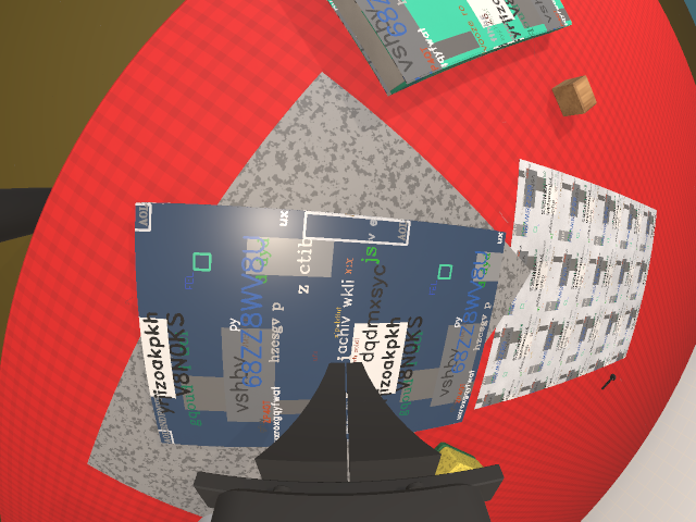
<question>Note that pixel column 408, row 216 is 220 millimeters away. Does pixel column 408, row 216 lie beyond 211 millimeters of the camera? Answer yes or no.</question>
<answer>yes</answer>
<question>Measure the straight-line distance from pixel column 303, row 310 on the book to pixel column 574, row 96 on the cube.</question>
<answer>290 millimeters</answer>
